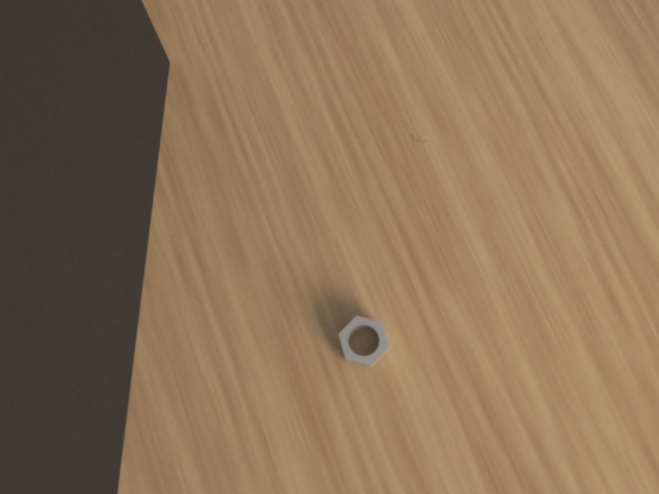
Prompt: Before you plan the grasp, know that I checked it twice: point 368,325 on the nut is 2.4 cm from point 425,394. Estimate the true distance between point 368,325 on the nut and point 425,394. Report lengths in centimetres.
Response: 2.4

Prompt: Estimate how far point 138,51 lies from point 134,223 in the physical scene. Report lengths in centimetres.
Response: 4.6

